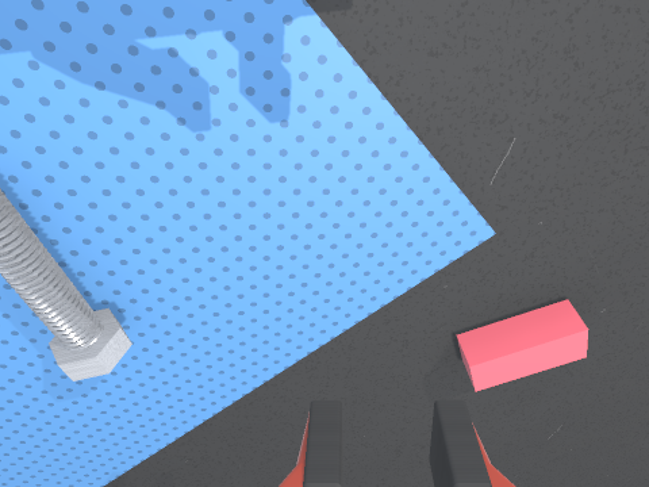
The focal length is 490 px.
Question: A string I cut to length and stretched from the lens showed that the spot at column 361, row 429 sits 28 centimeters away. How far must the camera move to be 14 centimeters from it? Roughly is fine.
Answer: Going by the figure you gave, it's 14 centimeters.

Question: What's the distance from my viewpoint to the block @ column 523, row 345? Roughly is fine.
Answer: Depth: 22 centimeters.

